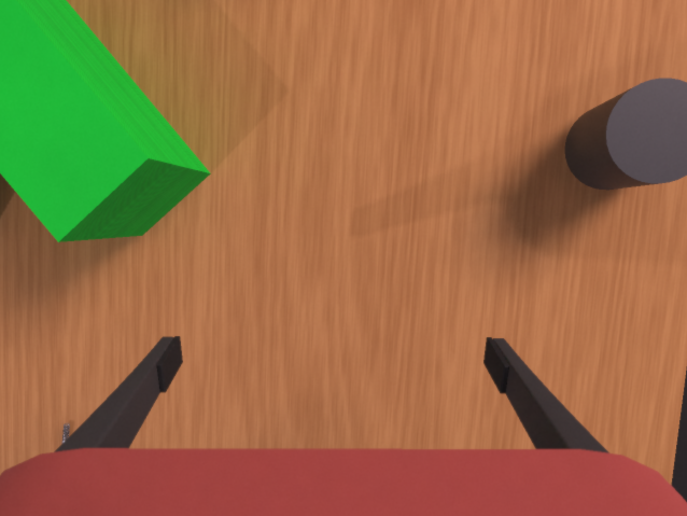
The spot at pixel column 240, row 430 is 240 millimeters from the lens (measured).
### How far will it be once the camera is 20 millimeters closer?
220 millimeters

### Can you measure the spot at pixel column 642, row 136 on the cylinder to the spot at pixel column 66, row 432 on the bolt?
Around 288 millimeters

